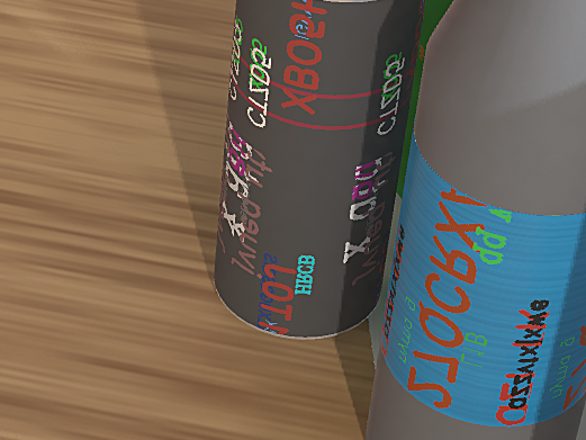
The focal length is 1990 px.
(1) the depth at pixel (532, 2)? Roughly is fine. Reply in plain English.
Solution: I'd say 47 centimeters.
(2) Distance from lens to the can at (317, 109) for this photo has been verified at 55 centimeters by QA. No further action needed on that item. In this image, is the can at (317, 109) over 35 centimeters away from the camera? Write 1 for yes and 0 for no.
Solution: 1
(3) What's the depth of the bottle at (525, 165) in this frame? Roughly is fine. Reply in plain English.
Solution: The depth is 48 centimeters.
